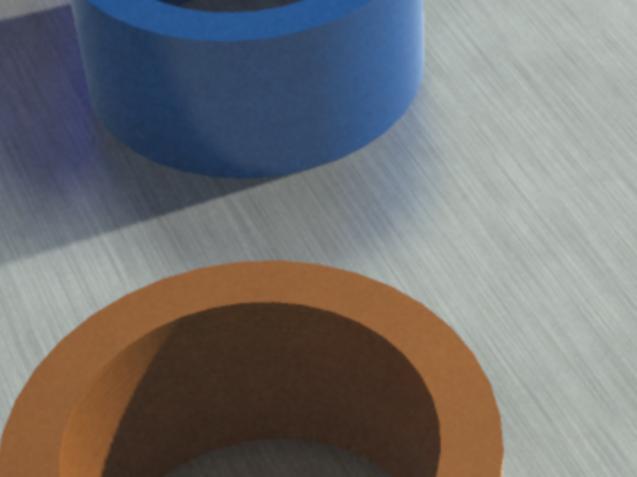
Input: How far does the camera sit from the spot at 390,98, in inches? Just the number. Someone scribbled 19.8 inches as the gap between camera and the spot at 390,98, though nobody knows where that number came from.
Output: 18.1
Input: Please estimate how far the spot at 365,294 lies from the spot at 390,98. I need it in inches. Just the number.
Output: 4.5
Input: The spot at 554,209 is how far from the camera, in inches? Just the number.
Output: 17.4
